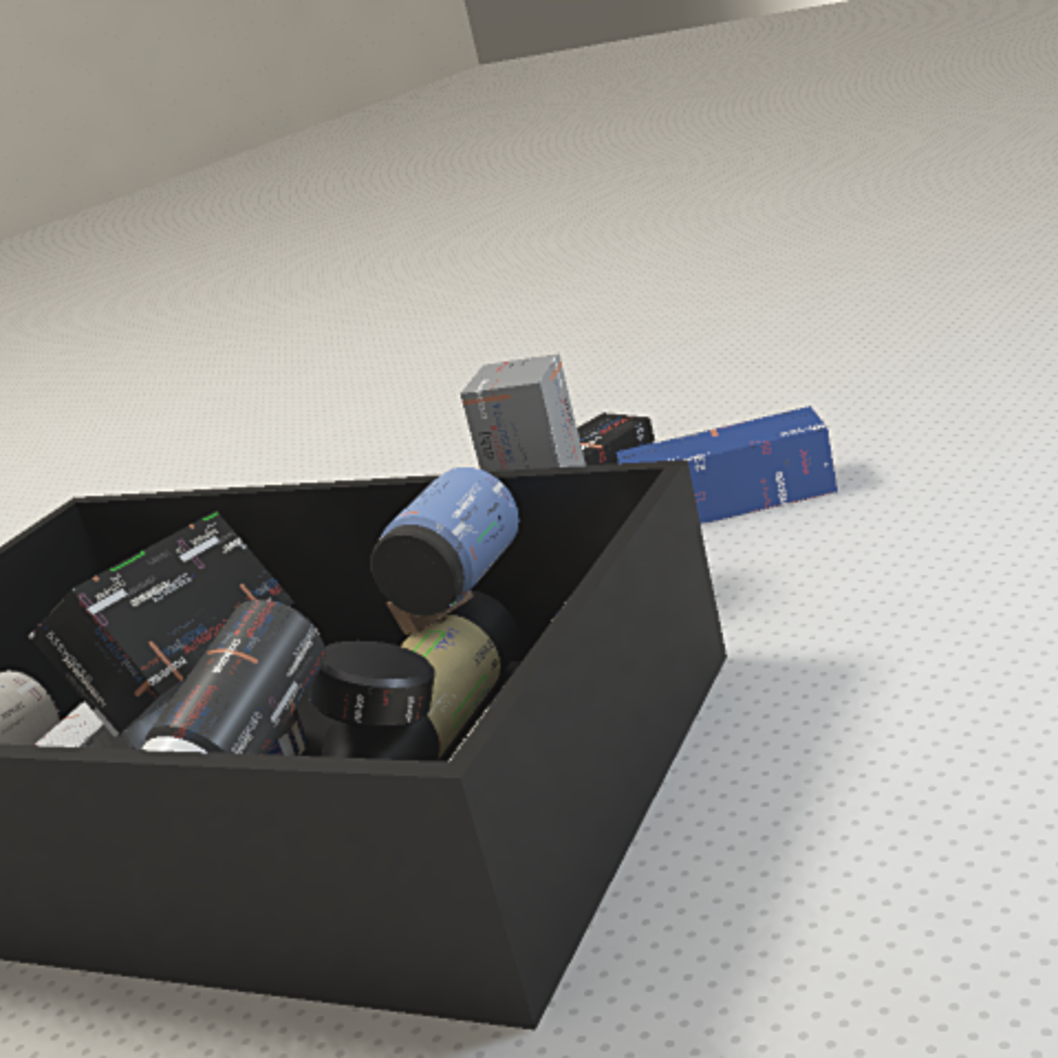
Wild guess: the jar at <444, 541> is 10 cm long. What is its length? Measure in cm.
12.2 cm
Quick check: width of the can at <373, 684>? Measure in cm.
7.7 cm
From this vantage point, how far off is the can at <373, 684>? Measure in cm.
94.2 cm
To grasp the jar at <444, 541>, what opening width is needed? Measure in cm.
6.9 cm
